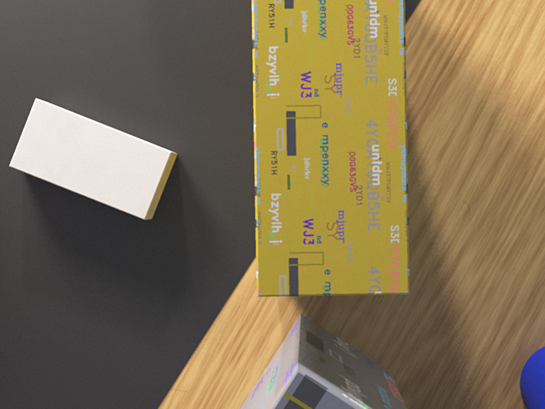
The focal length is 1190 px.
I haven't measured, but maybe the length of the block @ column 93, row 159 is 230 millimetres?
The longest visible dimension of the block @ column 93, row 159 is 83 millimetres.
